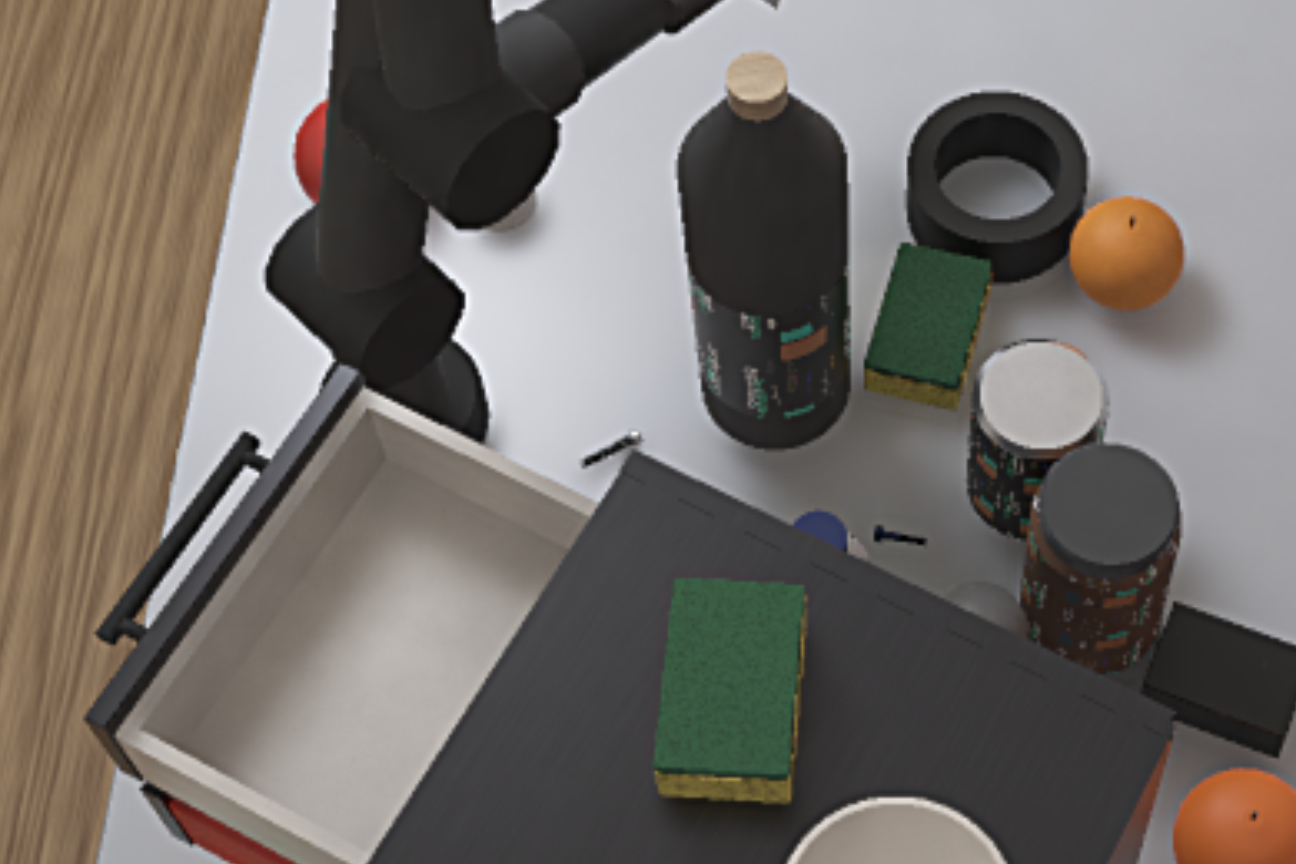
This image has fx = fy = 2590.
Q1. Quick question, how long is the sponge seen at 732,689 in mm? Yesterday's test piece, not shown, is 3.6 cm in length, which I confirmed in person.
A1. 95

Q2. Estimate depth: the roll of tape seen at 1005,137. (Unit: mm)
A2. 1589

